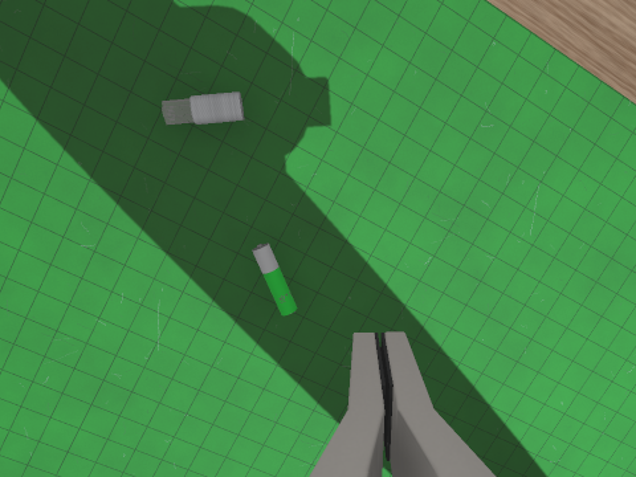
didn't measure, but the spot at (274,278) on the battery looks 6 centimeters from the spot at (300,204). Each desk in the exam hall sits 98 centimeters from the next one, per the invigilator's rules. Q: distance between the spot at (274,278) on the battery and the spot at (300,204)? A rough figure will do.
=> 5 centimeters
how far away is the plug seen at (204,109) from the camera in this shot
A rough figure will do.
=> 22 centimeters
